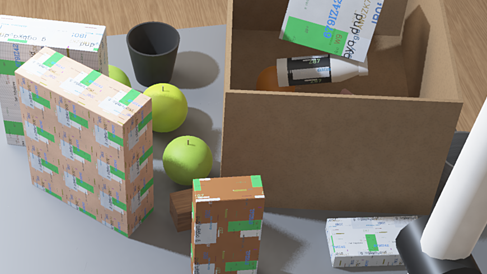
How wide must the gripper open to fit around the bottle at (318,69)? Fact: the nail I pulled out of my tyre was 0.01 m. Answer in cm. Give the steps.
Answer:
Distance ≈ 144.4 cm
Edges: (321, 54), (323, 82)
Apparent size = √((323 − 321)² + (82 − 54)²) = 28 px
Focal length ≈ 970 px
Real size = distance × apparent size / focal length = 144.4 × 28 / 970 = 4.2 cm
